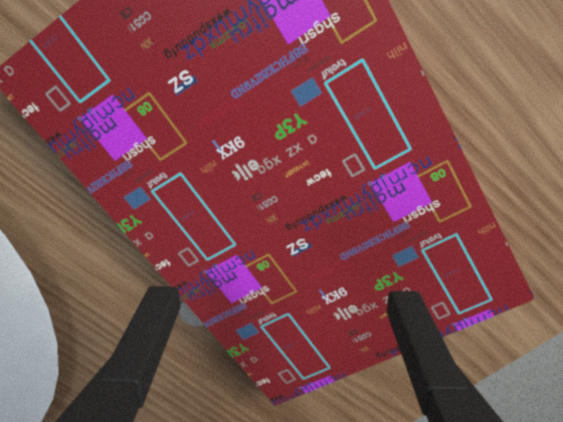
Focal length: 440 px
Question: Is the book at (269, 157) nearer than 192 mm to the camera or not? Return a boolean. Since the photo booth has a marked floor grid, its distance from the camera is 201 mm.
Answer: False

